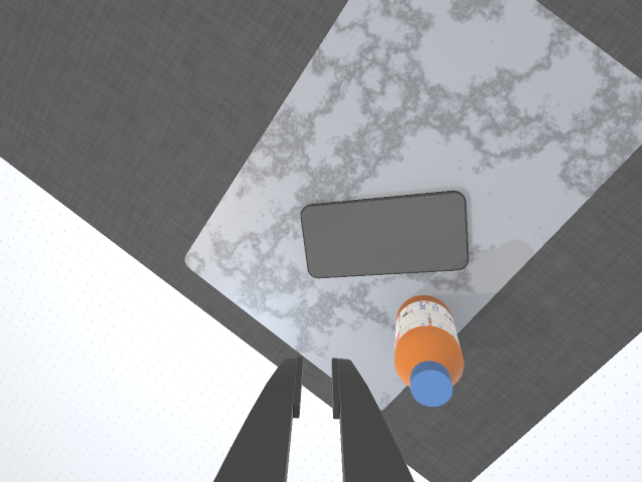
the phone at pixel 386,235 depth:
397 mm.
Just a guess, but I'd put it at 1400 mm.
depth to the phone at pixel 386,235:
397 mm.
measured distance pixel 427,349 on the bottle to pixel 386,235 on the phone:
118 mm.
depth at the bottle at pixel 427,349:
322 mm.
